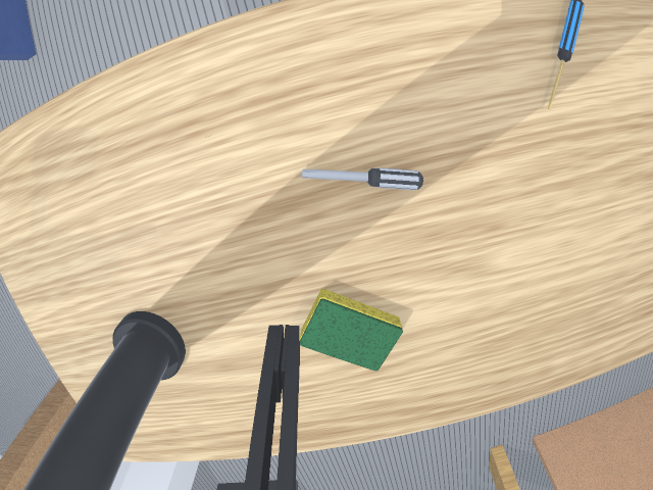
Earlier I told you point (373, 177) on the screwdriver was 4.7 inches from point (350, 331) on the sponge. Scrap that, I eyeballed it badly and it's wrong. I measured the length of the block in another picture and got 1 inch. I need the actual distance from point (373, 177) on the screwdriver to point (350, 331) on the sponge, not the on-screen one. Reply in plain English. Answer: They're about 6.1 inches apart.
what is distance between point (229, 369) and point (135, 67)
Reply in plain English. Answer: I'd say 13.6 inches.
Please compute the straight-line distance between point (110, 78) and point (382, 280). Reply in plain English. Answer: roughly 13.4 inches
